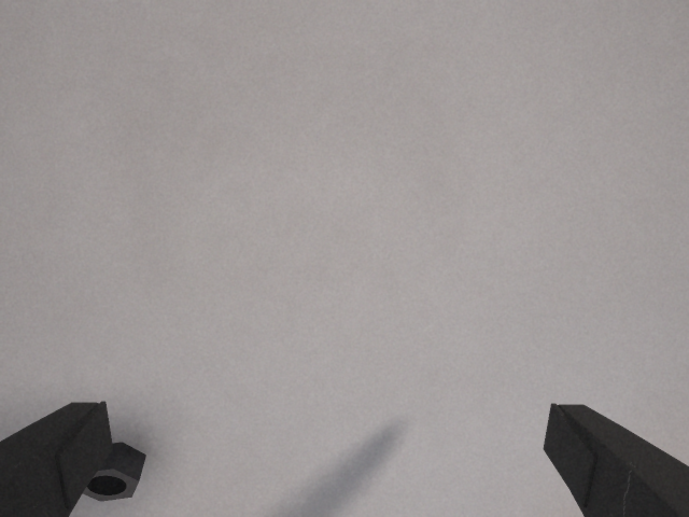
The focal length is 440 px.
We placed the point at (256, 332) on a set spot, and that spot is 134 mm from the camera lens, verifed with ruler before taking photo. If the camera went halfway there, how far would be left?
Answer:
67 mm
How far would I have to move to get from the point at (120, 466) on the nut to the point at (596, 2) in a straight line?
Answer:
about 191 mm
